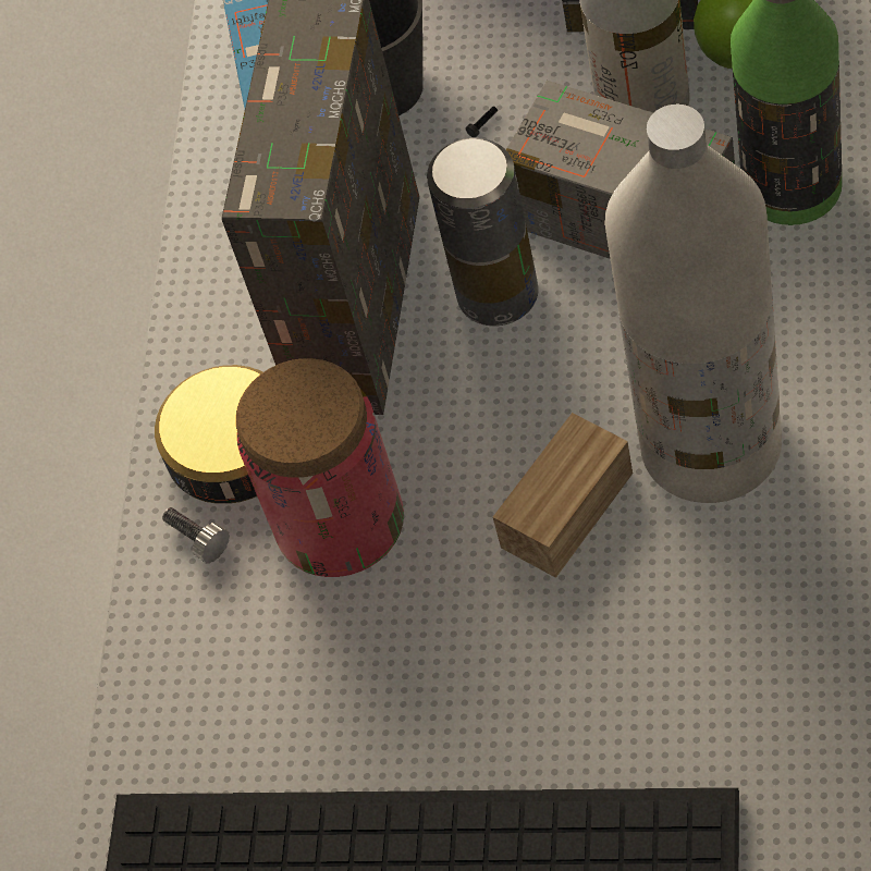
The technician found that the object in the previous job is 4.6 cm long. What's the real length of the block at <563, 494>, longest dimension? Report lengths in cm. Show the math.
Depth ≈ 154.1 cm
Opposite edges: (517, 557), (608, 432)
Size in the image = √((608 - 517)² + (557 - 432)²) = 155 px
Focal length ≈ 2560 px
Actual size = depth · size in the image / focal length = 154.1 · 155 / 2560 = 9.3 cm
